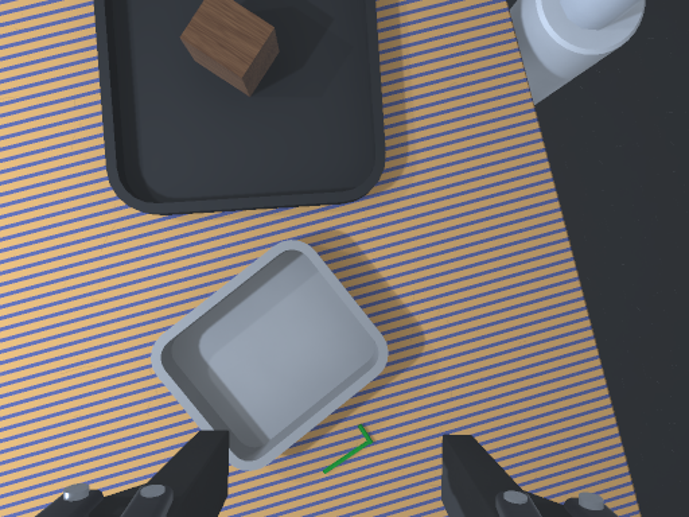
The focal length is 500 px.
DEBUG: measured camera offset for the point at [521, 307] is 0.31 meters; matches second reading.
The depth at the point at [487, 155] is 0.308 meters.
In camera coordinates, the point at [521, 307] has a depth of 0.31 meters.
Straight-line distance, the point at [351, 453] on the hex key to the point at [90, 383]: 0.161 meters.
